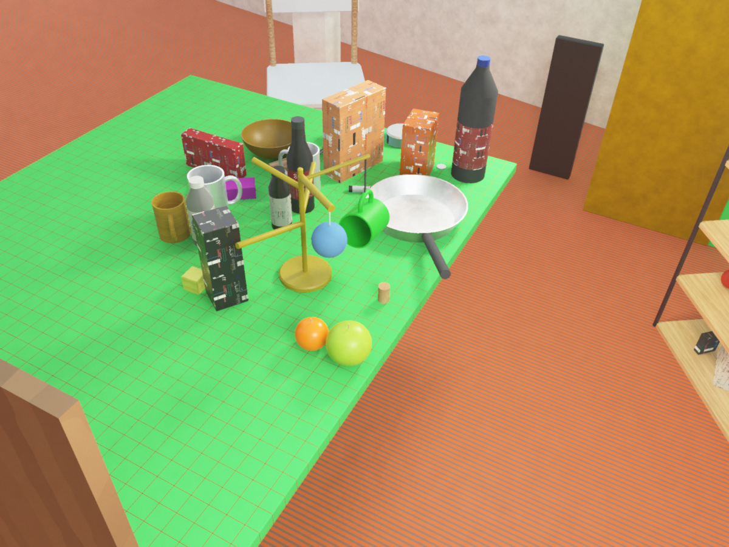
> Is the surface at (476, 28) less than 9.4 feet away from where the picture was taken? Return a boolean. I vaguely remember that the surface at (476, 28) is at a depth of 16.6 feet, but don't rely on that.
false
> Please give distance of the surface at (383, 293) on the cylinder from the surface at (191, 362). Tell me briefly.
About 1.3 feet, straight-line.
